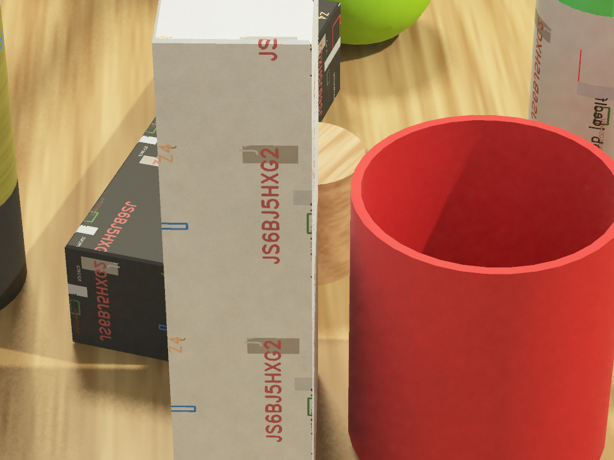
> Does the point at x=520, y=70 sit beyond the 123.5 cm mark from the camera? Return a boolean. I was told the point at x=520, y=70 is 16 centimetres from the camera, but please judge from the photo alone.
False.
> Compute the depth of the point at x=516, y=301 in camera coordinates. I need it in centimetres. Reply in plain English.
Looks like 58.5 cm.
